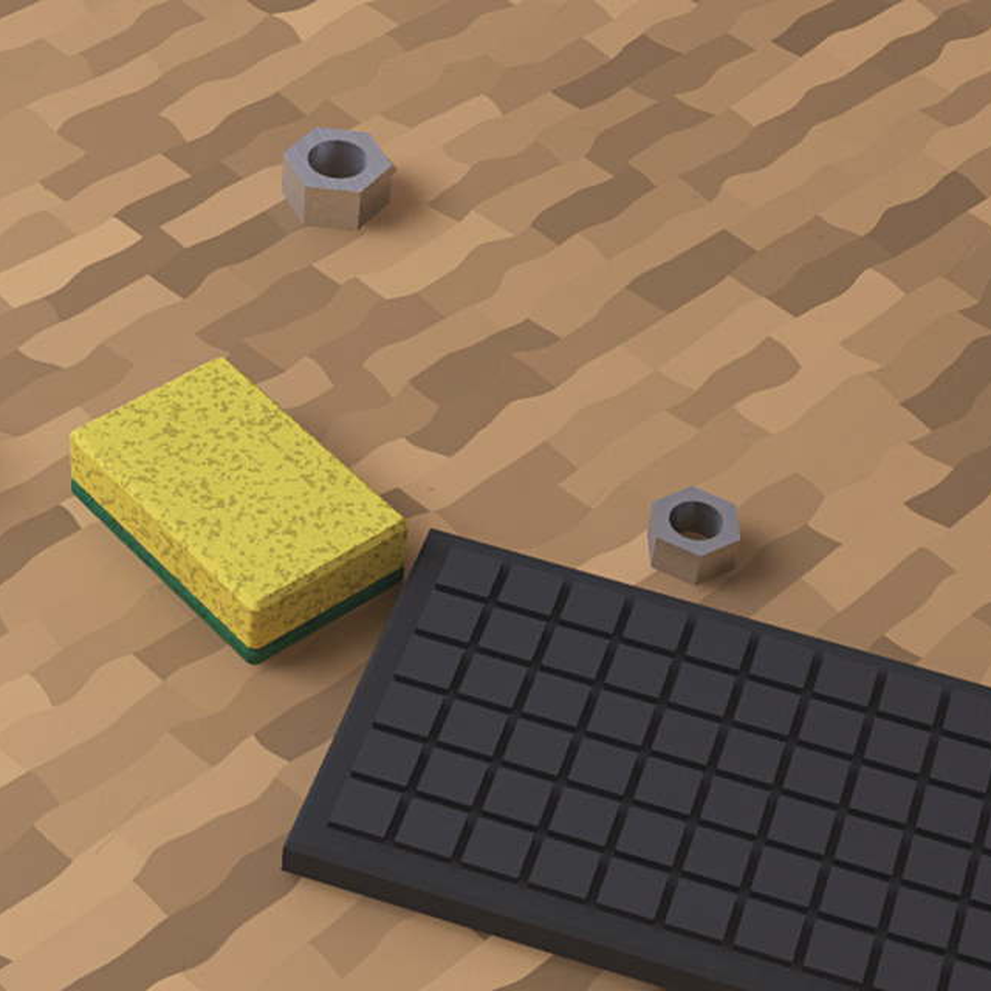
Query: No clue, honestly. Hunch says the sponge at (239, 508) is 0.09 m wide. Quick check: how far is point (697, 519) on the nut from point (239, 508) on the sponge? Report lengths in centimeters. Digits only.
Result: 14.4
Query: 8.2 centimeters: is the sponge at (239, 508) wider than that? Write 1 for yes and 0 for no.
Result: 0
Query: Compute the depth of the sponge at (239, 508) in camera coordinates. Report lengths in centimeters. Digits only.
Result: 88.5
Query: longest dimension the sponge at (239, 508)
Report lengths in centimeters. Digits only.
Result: 9.4
